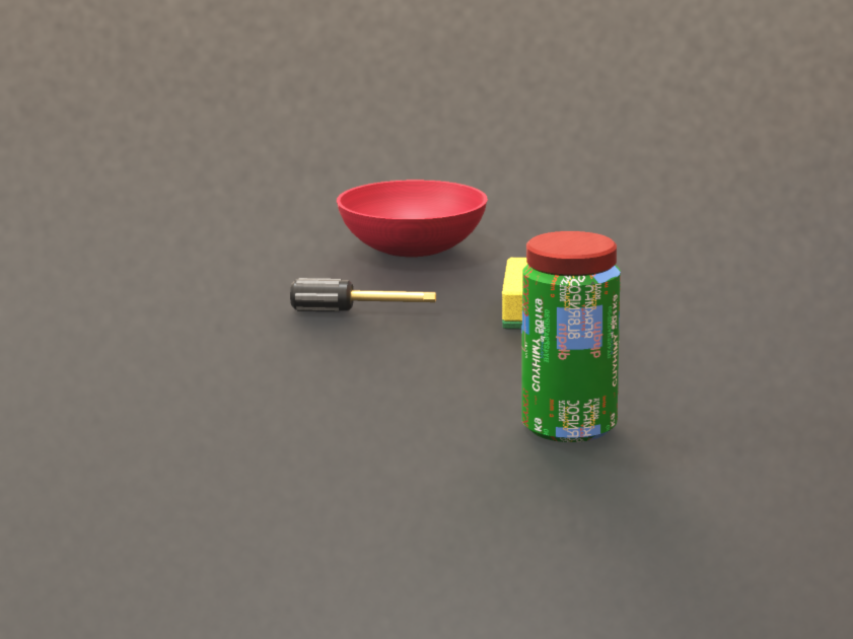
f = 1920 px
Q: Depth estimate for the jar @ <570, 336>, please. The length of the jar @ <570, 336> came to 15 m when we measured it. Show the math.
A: 15 m can't be right, so I'll go by the picture.
True span ≈ 14.5 cm
Opposite edges: (570, 441), (571, 231)
Span in pixels = √((571 - 570)² + (441 - 231)²) = 210 px
Depth = focal length · true span / span in pixels = 1920 · 14.5 / 210 = 132.6 cm
